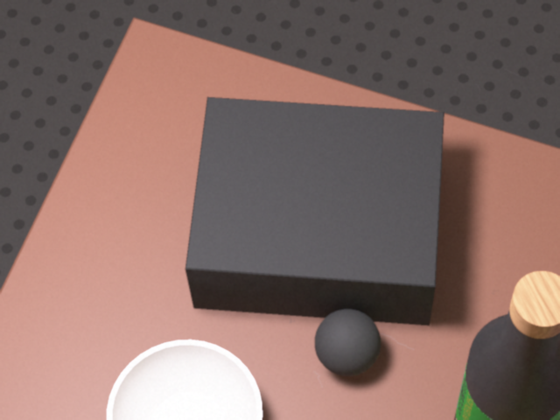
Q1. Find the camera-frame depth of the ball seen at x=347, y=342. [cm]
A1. Its depth is about 96.7cm.

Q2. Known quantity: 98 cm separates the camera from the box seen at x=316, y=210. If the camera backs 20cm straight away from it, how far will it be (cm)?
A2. Going by the figure you gave, it's 118cm.

